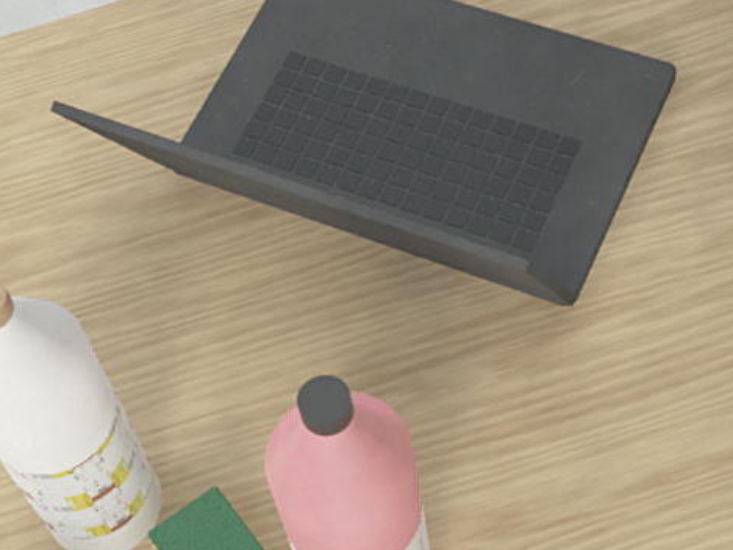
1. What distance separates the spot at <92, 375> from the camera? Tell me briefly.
About 1.017 m.
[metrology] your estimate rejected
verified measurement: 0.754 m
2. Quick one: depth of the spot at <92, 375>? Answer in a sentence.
The depth is 0.754 m.
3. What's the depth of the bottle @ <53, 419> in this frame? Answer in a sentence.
The depth is 0.738 m.
